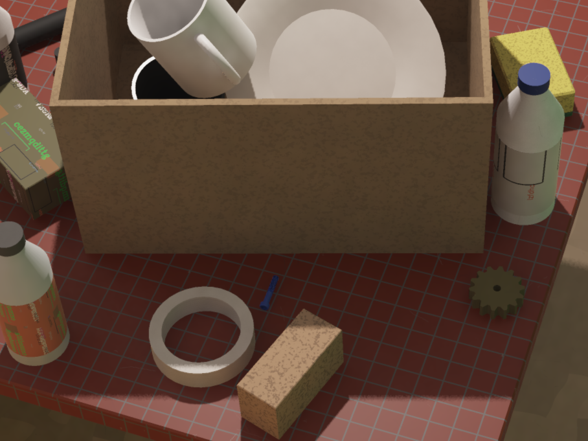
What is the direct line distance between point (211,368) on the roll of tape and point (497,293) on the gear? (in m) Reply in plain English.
approx 0.29 m
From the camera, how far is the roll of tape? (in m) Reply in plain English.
Looks like 1.5 m.
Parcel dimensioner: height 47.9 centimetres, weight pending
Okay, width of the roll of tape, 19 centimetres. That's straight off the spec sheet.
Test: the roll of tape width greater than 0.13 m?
Yes.
